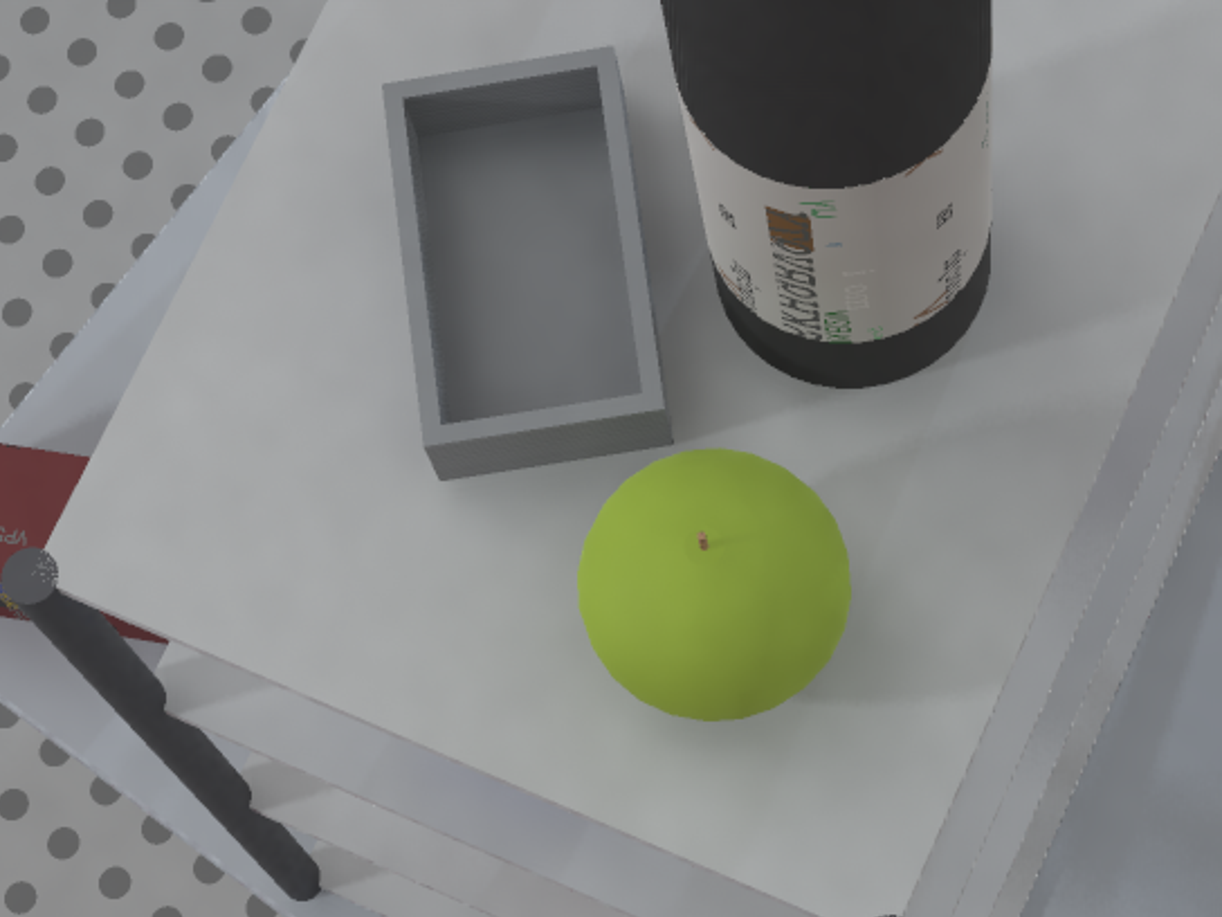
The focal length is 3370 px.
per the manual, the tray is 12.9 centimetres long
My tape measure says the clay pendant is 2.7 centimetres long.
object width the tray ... 7.6 centimetres
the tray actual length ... 12.9 centimetres
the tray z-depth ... 108.8 centimetres
